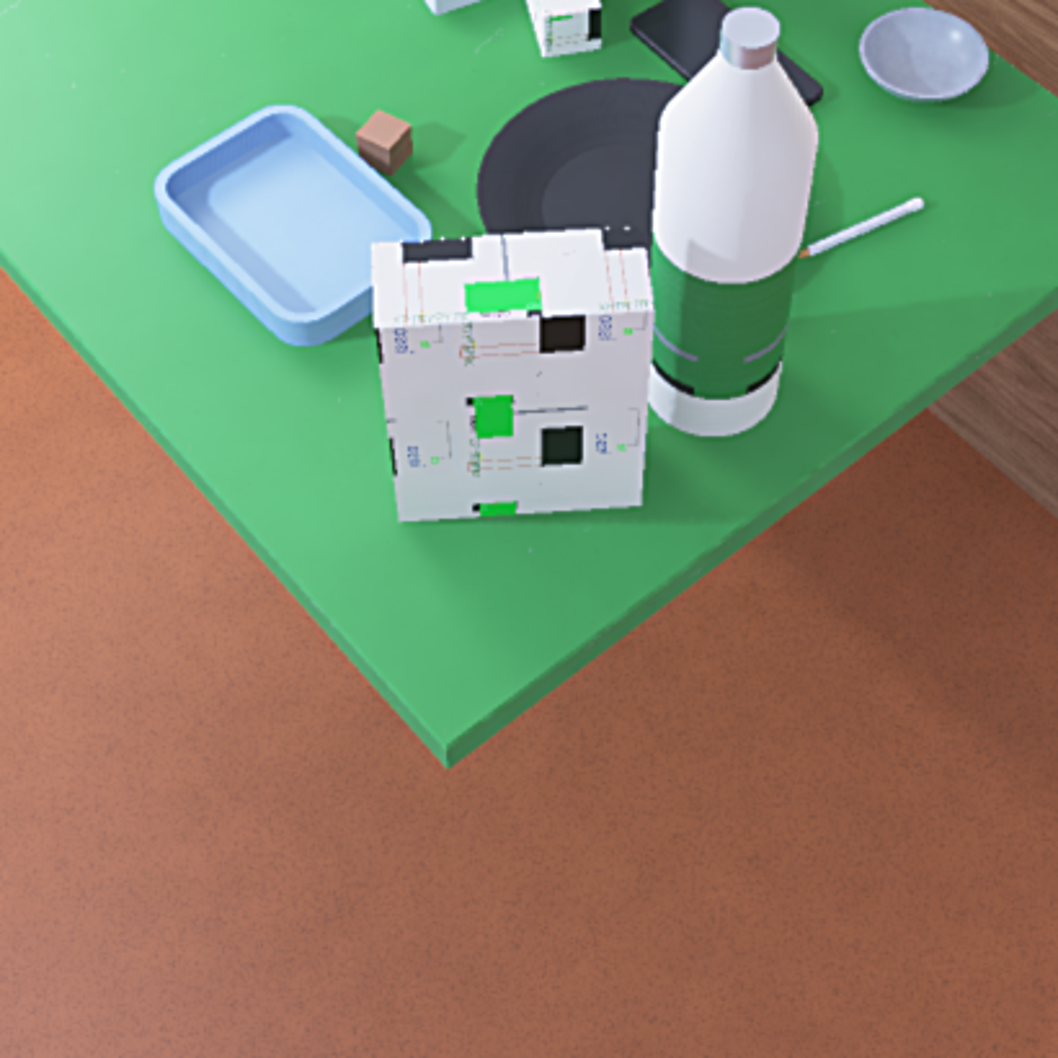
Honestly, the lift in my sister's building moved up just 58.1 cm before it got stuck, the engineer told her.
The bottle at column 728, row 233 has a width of 8.2 cm.
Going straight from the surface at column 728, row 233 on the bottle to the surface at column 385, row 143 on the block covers 36 cm.
